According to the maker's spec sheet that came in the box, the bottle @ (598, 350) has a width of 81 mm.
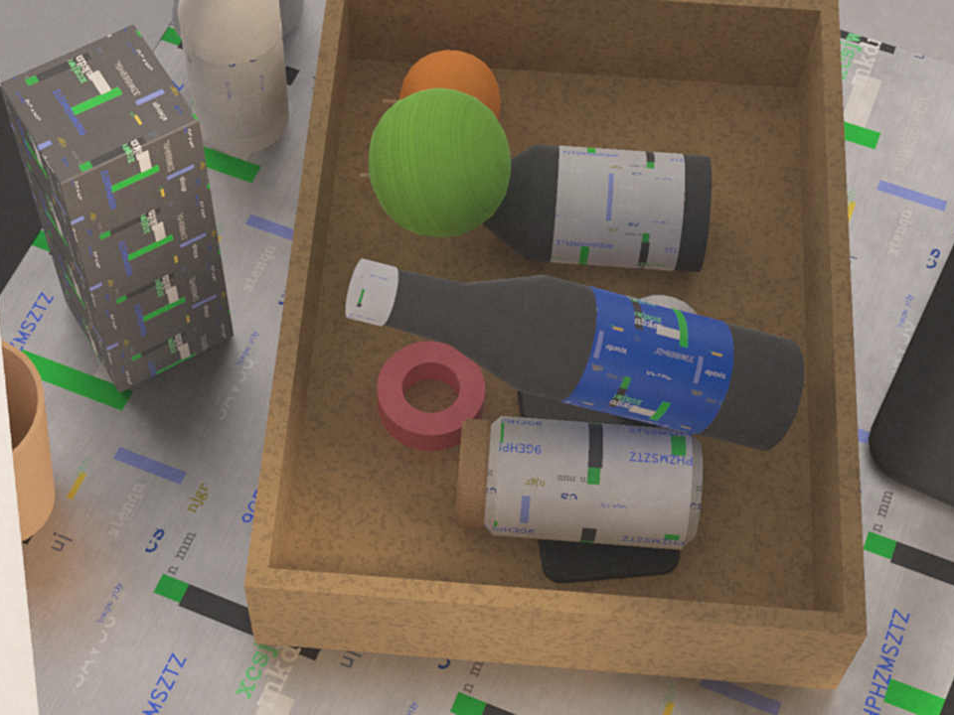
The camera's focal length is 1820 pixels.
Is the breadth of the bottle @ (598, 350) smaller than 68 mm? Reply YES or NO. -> NO.
